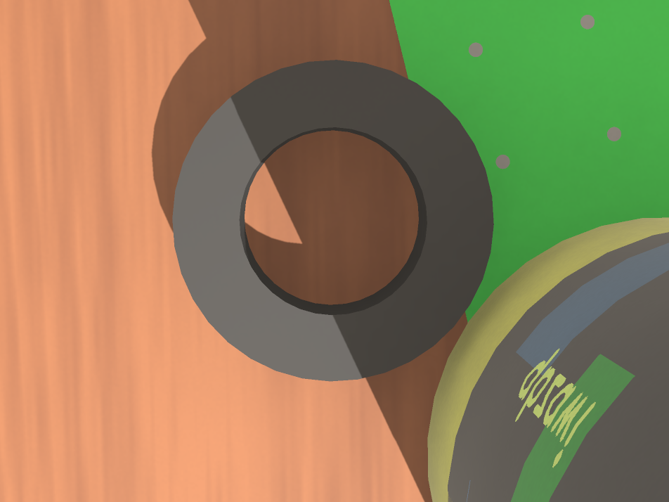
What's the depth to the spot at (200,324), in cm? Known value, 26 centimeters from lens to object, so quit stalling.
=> 26 centimeters
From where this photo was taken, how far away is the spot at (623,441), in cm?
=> about 13.7 centimeters
